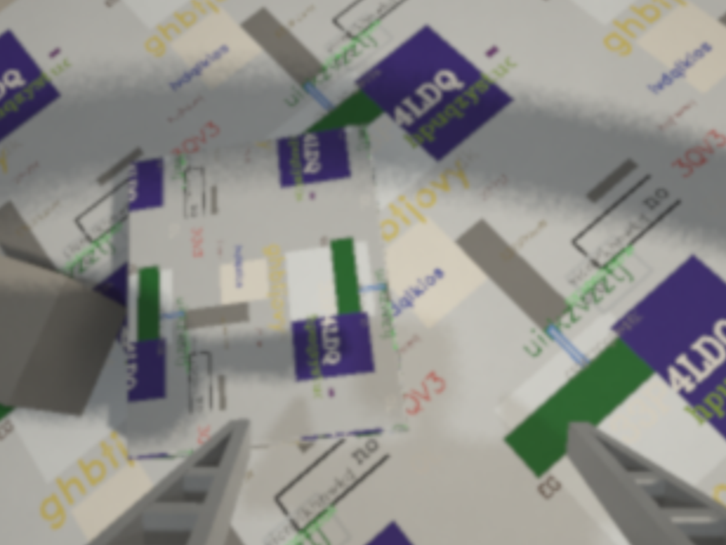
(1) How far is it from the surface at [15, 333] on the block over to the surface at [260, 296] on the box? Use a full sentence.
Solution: The 3D distance between the surface at [15, 333] on the block and the surface at [260, 296] on the box comes to 0.097m.
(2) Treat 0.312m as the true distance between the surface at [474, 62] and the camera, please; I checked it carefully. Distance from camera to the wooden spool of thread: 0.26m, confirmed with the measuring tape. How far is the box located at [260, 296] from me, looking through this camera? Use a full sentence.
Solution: In camera coordinates, the box located at [260, 296] has a depth of 0.25m.
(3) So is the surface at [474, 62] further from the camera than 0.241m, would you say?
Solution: Yes.
